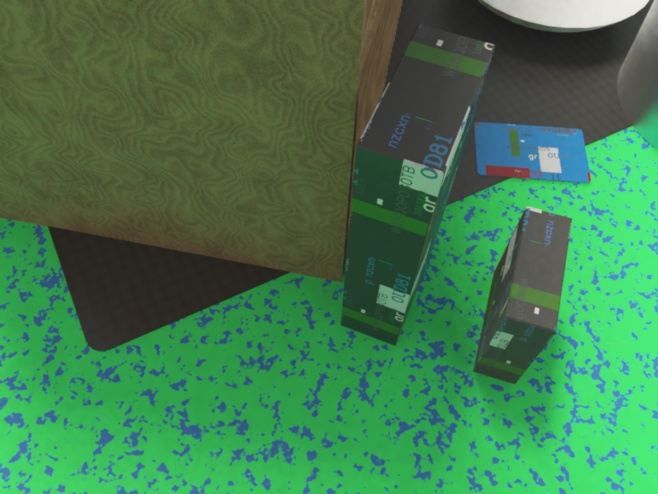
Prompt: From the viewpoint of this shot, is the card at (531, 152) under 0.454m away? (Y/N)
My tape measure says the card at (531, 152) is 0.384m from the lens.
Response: Y

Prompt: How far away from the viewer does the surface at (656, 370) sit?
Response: The distance between the lens and the surface at (656, 370) is 0.313m.

